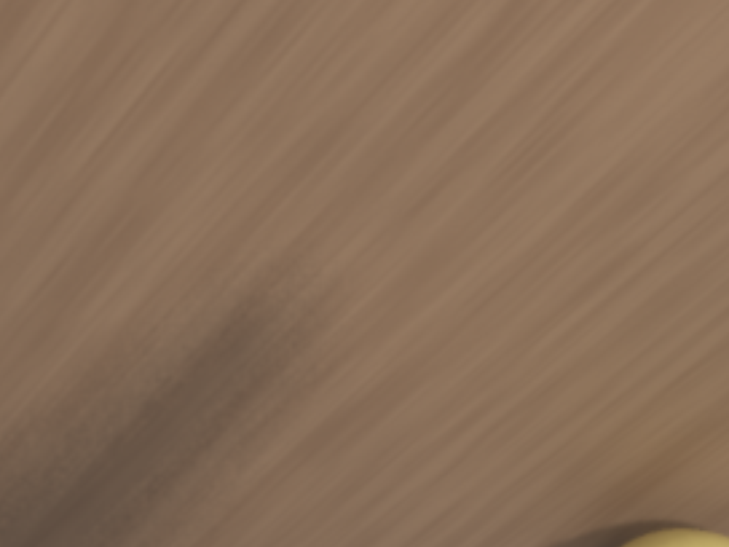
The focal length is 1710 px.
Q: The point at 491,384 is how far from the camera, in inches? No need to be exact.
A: The point at 491,384 sits about 11 in away.
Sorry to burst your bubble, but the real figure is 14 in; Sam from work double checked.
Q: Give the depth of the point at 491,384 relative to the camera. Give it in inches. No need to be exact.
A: It's 14 in.
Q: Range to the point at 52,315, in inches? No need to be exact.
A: 13 in.
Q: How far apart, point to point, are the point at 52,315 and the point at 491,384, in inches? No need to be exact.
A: 4 in
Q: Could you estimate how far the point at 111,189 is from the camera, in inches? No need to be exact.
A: It's 12 in away.
